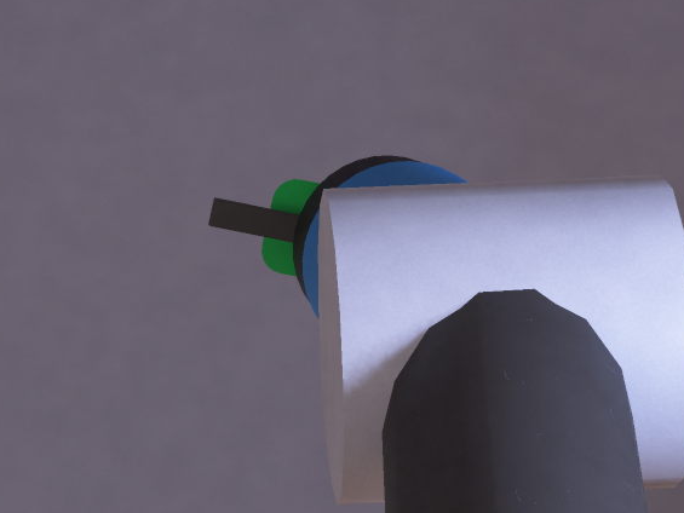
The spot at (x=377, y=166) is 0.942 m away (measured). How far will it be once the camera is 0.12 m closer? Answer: 0.822 m
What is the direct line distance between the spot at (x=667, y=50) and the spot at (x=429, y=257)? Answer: 1.868 m
